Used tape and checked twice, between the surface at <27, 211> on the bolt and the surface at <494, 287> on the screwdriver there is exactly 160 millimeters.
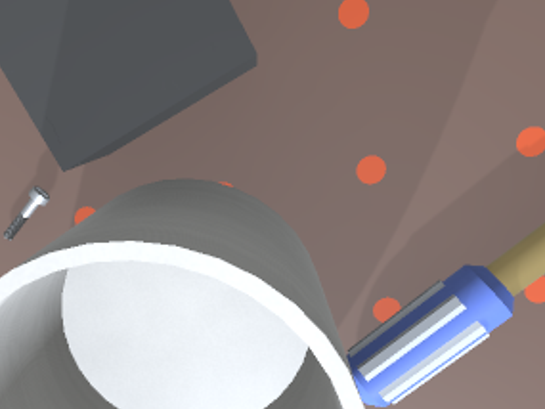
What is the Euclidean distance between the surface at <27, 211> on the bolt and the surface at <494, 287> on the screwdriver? 160 millimeters
